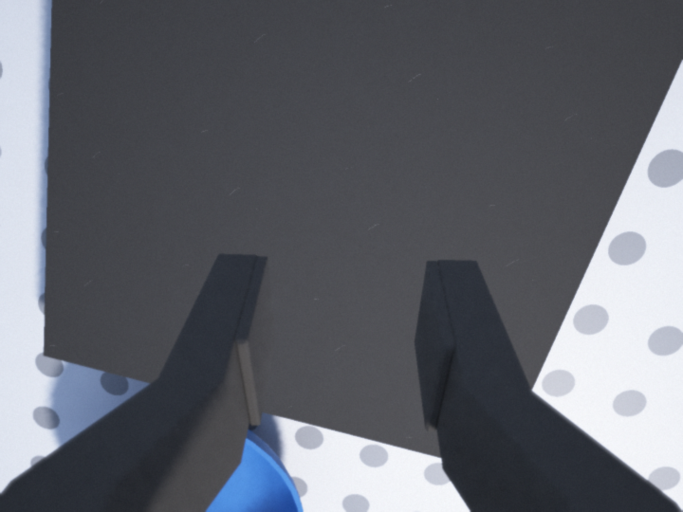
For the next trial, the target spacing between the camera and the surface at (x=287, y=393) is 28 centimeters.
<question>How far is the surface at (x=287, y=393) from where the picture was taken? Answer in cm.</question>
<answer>approximately 24.7 centimeters</answer>
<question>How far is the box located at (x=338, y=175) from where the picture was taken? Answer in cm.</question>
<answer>approximately 20.7 centimeters</answer>
